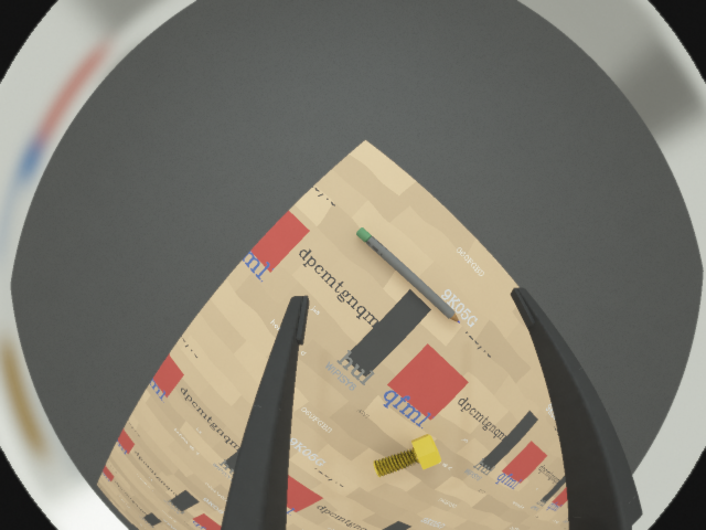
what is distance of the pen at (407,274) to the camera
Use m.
0.165
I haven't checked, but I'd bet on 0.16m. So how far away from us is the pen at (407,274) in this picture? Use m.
0.165
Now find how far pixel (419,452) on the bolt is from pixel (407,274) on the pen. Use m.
0.132
